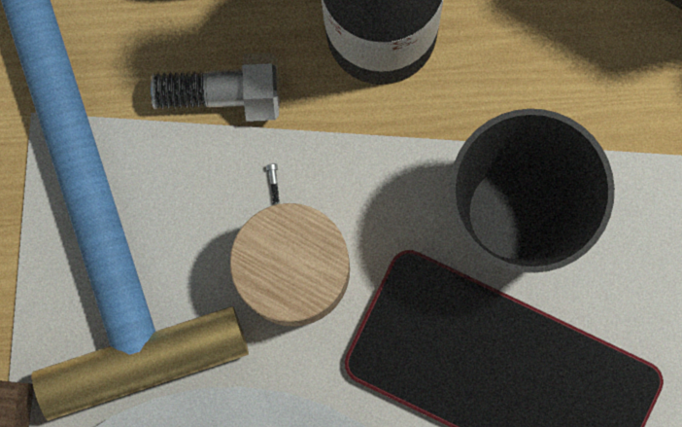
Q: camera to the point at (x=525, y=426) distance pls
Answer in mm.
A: 976
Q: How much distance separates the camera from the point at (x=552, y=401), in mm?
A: 977
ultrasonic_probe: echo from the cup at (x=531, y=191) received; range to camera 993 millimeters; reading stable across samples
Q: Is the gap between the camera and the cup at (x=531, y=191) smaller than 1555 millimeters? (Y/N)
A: Y
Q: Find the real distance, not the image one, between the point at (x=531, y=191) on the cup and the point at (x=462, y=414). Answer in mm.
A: 124
